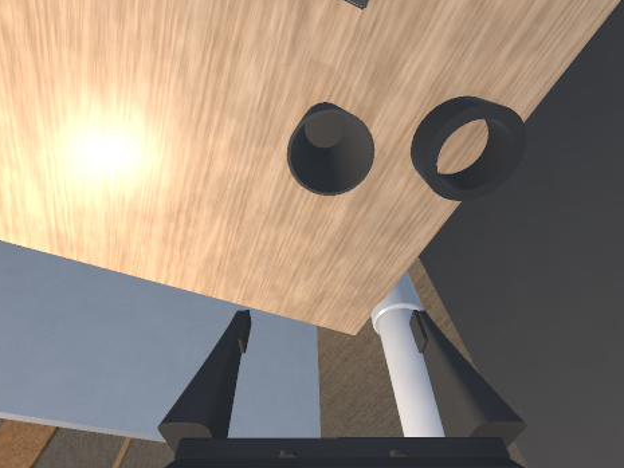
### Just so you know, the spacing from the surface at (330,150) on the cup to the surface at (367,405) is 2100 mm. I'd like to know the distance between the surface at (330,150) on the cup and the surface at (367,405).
2100 mm

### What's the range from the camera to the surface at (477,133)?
276 mm

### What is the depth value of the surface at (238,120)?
266 mm

